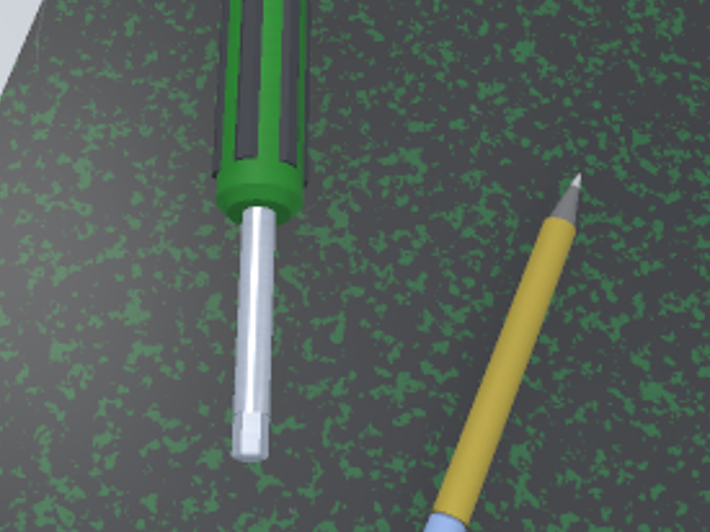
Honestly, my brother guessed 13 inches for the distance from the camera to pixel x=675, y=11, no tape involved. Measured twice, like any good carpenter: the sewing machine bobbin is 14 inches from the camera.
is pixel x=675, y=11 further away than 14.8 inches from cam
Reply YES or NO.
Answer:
NO
